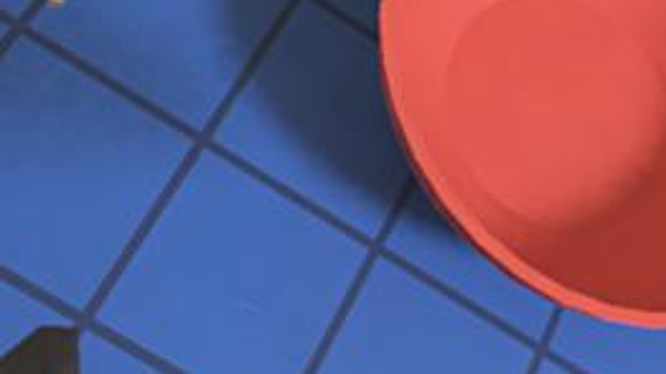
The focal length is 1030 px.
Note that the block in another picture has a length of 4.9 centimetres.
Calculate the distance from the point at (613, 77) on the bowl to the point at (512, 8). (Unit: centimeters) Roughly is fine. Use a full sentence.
Measured in 3D, the distance from the point at (613, 77) on the bowl to the point at (512, 8) is 3 centimetres.
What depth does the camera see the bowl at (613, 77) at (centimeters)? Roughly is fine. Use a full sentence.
Relative to the camera, the bowl at (613, 77) sits at a depth of 26 centimetres.
